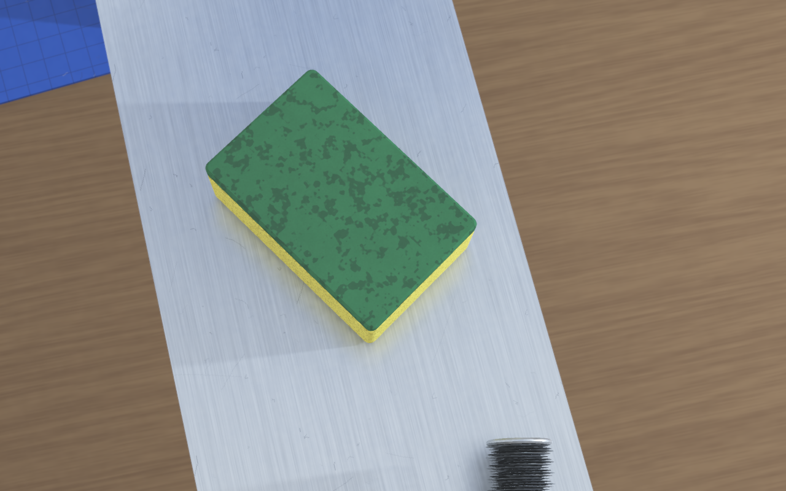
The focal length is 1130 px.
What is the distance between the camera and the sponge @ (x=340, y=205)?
17.4 inches
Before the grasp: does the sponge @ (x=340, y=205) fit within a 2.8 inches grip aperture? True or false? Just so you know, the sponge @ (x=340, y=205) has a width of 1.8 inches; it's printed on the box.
true
